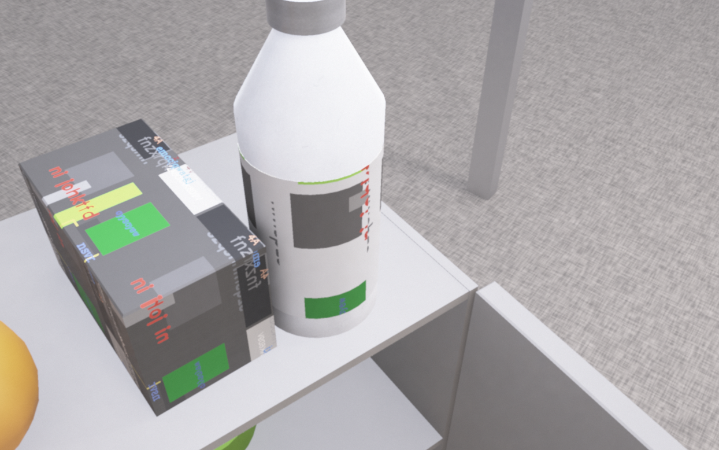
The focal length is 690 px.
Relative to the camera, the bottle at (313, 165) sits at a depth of 27 centimeters.
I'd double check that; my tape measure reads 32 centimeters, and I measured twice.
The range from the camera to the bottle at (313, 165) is 32 centimeters.
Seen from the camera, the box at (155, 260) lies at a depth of 34 centimeters.
